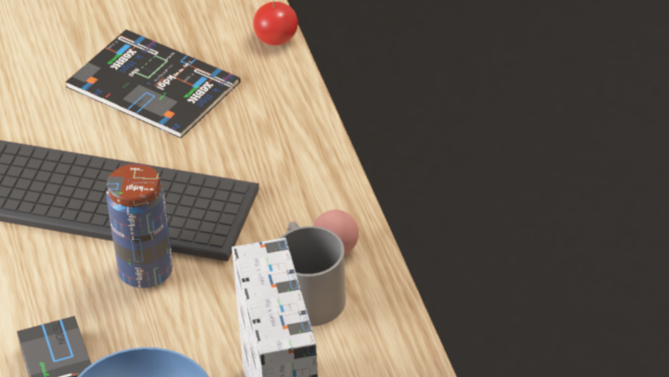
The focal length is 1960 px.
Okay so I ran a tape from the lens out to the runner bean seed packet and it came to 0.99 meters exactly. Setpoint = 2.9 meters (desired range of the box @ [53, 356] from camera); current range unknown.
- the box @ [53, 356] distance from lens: 2.21 meters
